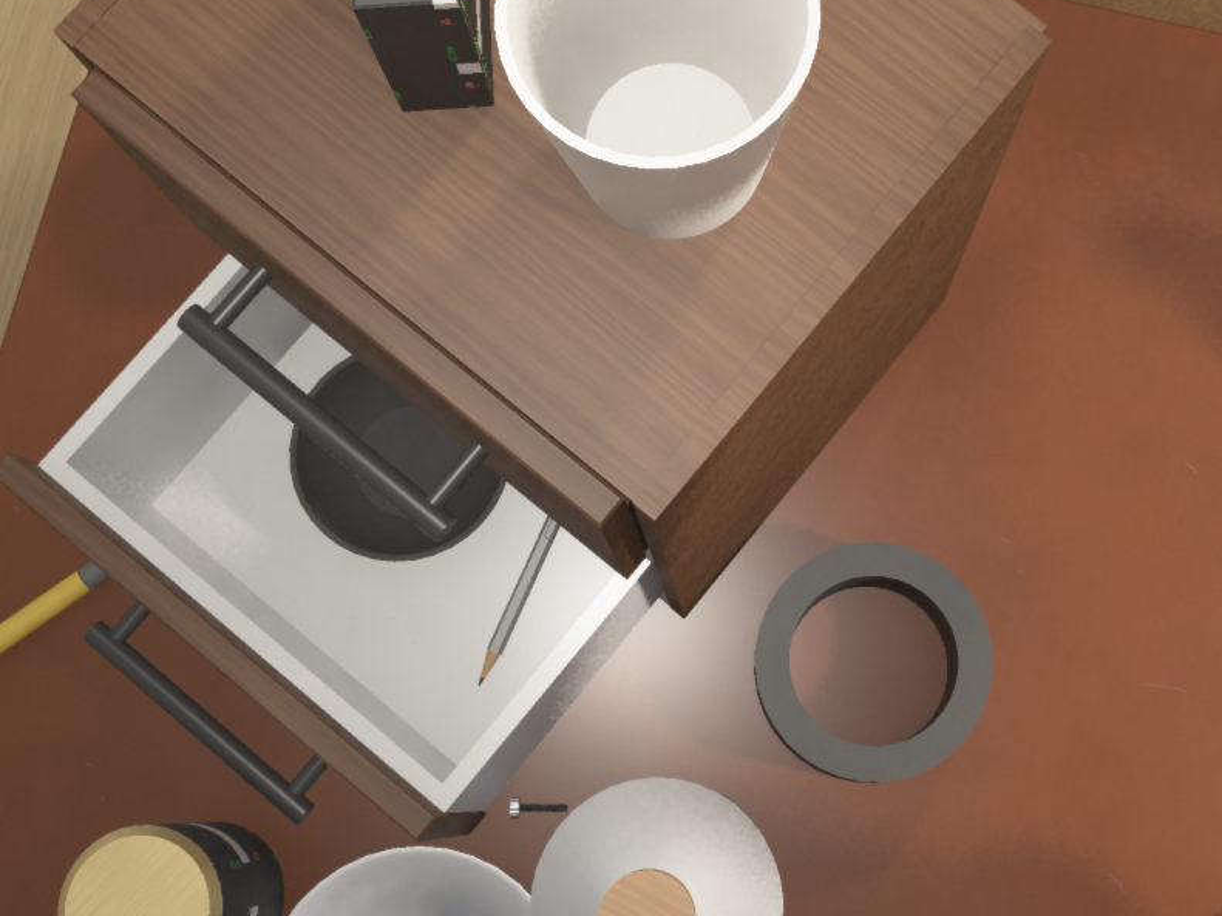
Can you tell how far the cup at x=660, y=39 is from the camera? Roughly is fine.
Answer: The distance between the lens and the cup at x=660, y=39 is 24 inches.
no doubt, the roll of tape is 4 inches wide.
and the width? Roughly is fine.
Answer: The roll of tape has a width of 4 inches.
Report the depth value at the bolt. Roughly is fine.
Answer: The distance between the lens and the bolt is 34 inches.
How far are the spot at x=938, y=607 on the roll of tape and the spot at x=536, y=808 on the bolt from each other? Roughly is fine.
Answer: Measured point to point, the spot at x=938, y=607 on the roll of tape and the spot at x=536, y=808 on the bolt are 8 inches apart.
